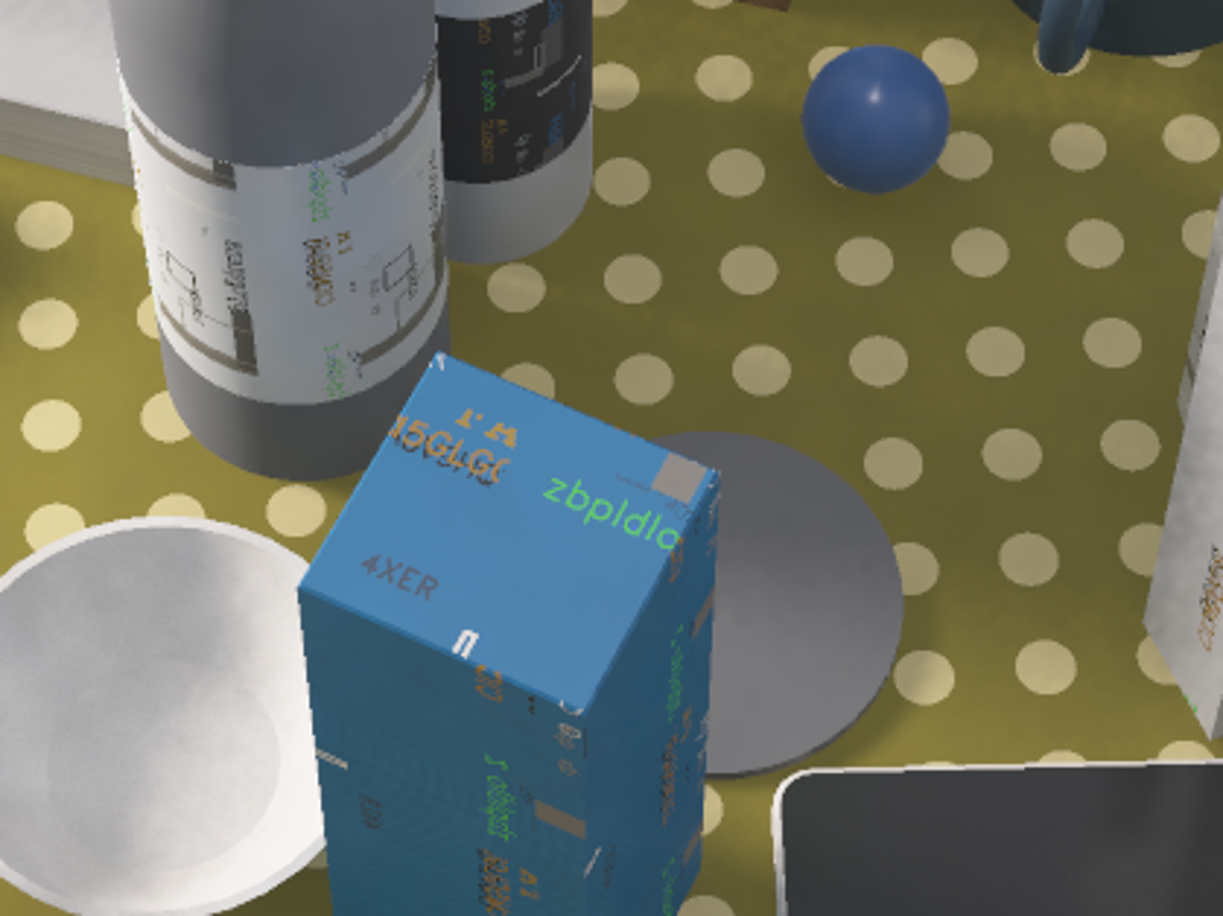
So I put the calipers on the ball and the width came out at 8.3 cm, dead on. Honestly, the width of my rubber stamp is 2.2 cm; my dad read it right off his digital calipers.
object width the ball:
8.3 cm
